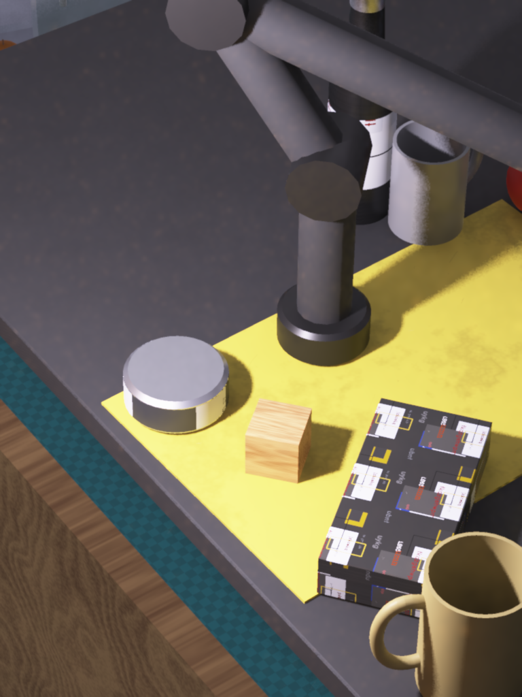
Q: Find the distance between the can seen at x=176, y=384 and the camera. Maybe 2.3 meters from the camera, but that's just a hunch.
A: 1.7 meters
